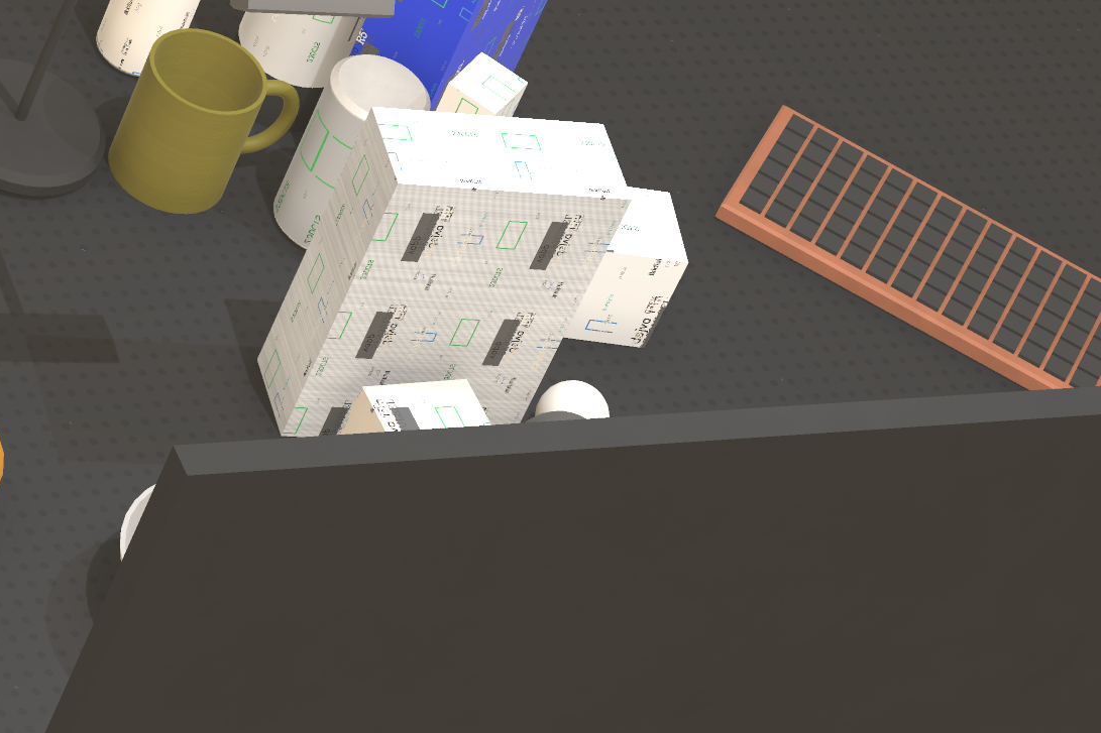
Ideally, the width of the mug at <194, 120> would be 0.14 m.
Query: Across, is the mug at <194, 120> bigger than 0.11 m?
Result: No
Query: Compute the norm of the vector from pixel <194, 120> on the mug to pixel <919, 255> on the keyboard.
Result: 0.54 m
